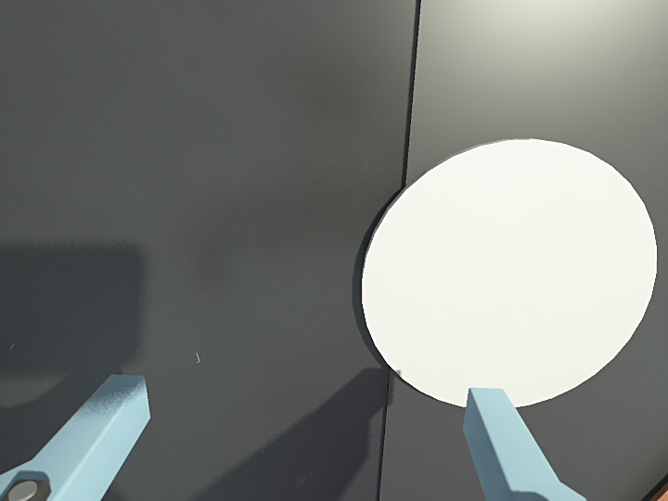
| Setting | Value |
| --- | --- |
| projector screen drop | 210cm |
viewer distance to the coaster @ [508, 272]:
16cm
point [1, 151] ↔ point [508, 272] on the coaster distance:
17.6cm
